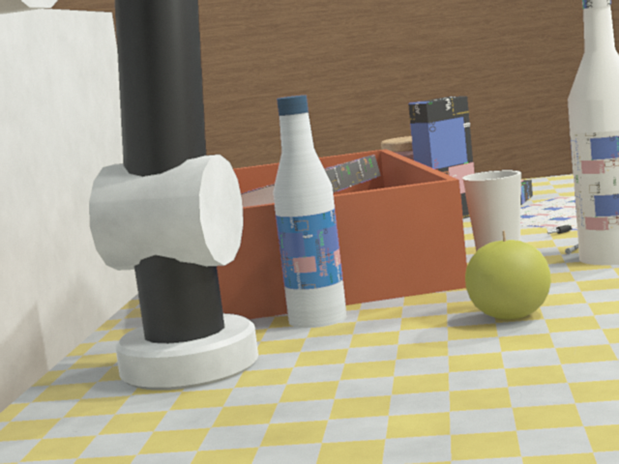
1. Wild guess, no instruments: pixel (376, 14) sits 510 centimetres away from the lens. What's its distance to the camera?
400.3 centimetres
